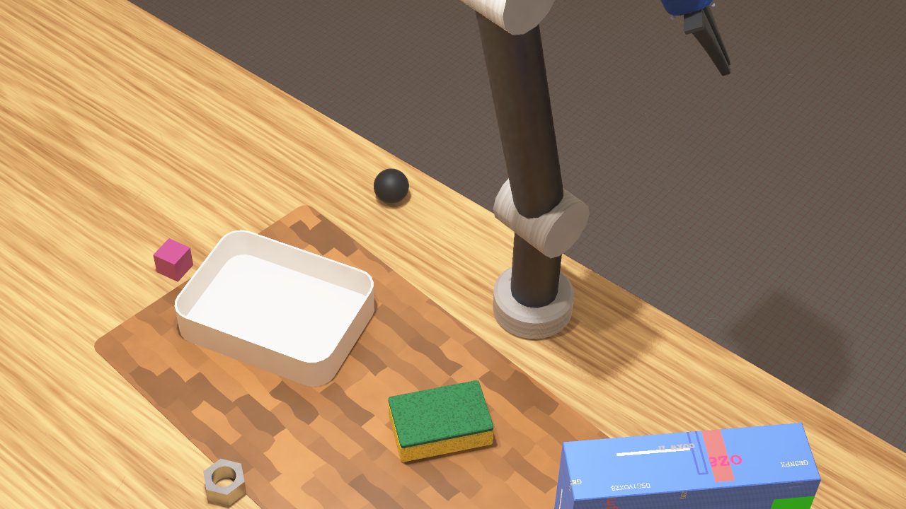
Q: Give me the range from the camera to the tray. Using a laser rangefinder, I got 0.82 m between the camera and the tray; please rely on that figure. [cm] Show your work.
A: Distance from the camera = 82.0 cm (your figure)
Answer: 82.0 cm
